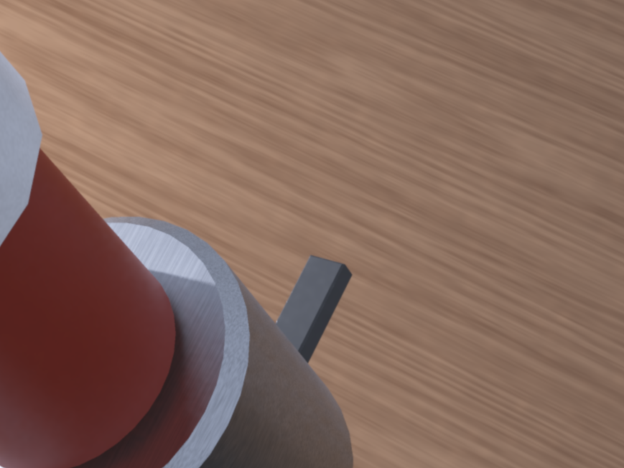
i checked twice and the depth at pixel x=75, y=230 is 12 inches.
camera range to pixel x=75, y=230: 12 inches.
